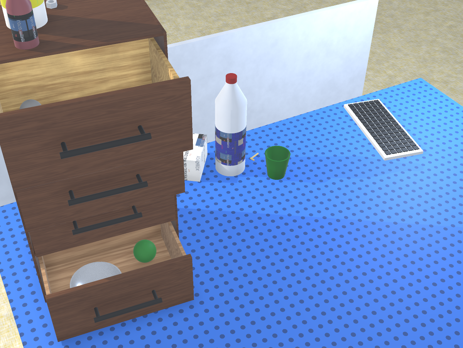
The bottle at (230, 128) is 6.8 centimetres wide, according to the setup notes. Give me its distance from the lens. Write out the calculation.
True span = 6.8 cm (from the question)
Opposite edges: (215, 124), (246, 124)
Apparent span = 246 - 215 = 31 px
Focal length: about 610 px
Depth = focal length * true span / apparent span = 610 * 6.8 / 31 = 133.8 cm
